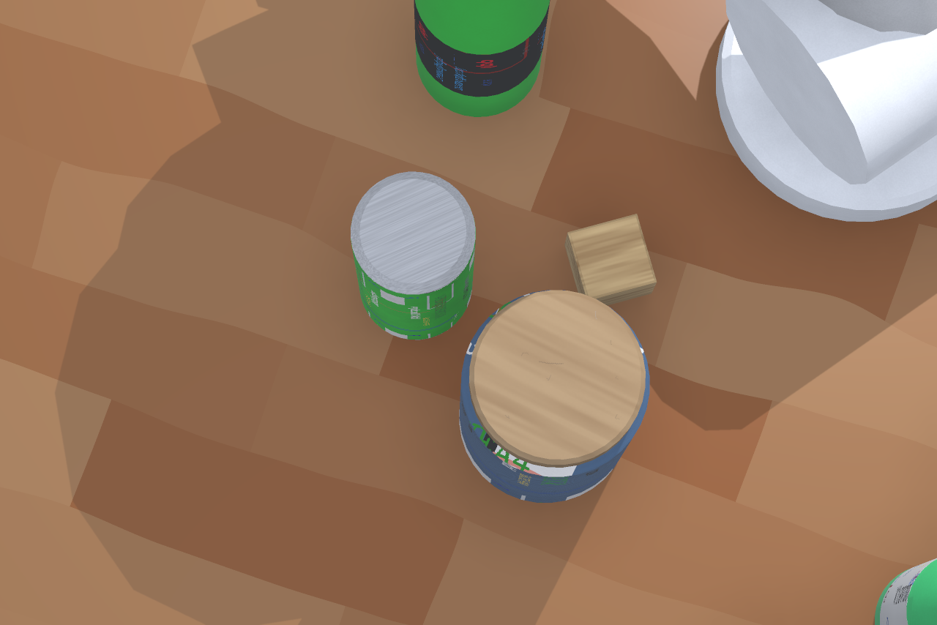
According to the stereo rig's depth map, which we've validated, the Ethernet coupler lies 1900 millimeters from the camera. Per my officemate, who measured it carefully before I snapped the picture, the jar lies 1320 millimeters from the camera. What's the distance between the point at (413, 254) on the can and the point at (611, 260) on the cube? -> Approximately 164 millimeters.
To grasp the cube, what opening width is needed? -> Approximately 43 millimeters.
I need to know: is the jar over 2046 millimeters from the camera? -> No.
